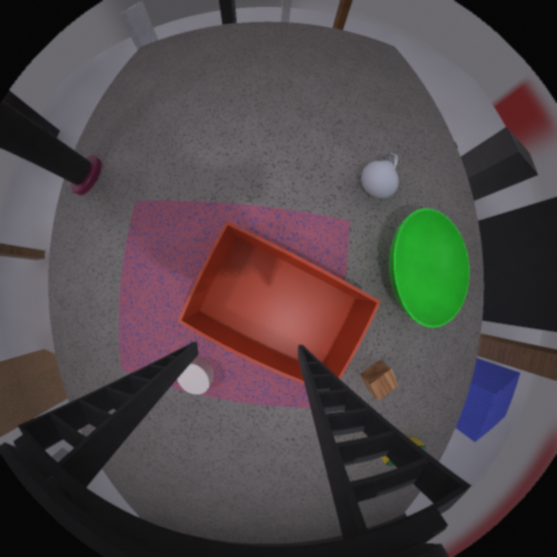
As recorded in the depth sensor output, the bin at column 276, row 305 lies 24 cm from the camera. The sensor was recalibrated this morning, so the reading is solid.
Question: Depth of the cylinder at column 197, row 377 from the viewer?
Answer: 21.2 cm

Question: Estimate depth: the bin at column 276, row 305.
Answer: 24 cm

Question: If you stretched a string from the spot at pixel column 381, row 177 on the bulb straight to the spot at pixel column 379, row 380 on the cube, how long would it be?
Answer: 25 cm

